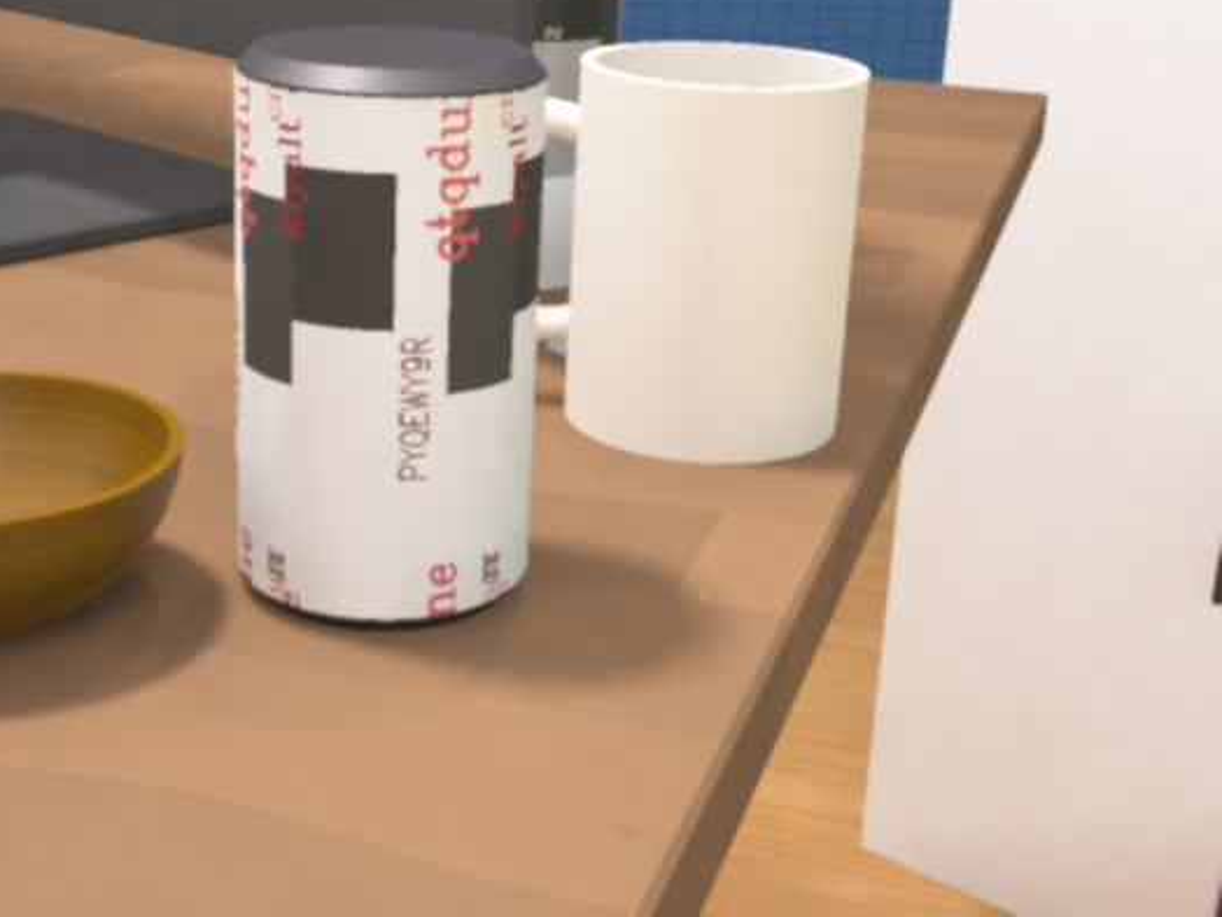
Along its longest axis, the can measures 13.1 cm.
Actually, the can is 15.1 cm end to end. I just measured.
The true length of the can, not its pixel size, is 15.1 cm.
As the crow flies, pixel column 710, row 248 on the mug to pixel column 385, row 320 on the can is 15.9 cm.
